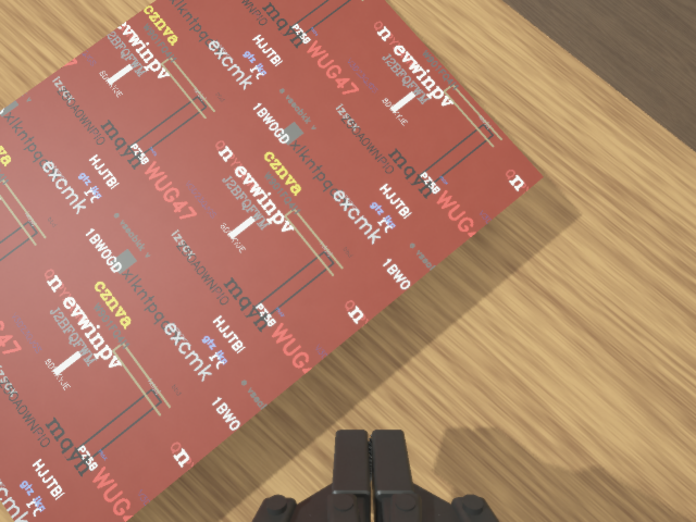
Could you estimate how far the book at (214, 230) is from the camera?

15 cm from the camera.

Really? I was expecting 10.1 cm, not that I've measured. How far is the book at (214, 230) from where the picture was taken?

15 cm from the camera.

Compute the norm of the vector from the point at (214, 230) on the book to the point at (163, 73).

Around 6.1 cm, point to point.

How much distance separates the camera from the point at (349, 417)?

The point at (349, 417) sits about 17.6 cm away.

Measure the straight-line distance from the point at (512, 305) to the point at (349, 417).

approx 8.1 cm

